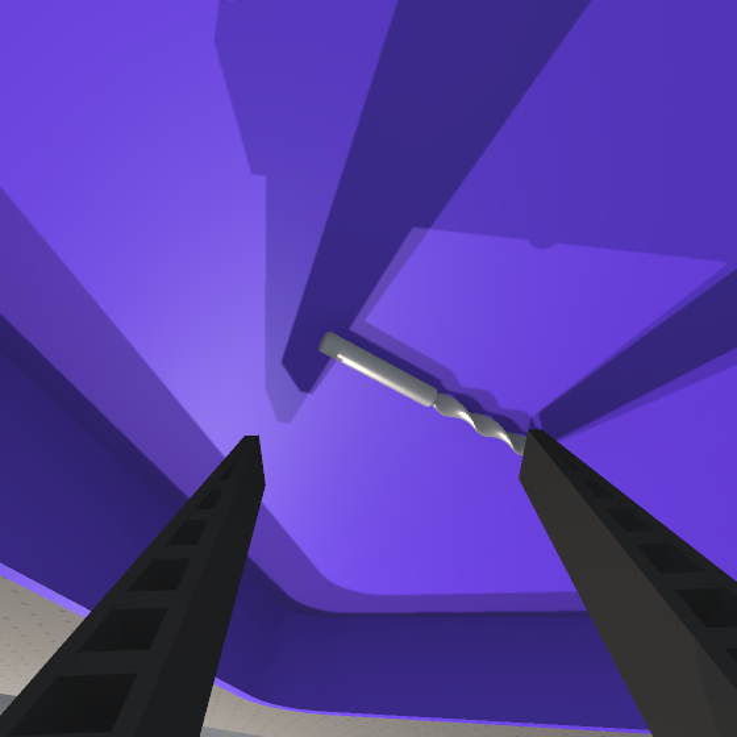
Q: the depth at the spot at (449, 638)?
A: 19.7 cm
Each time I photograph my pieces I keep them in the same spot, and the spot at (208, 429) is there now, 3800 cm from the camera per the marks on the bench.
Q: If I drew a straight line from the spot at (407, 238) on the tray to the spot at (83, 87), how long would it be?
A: 5.9 cm
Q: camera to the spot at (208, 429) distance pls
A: Roughly 12.1 cm. The 3800 cm figure must have the wrong number or unit.
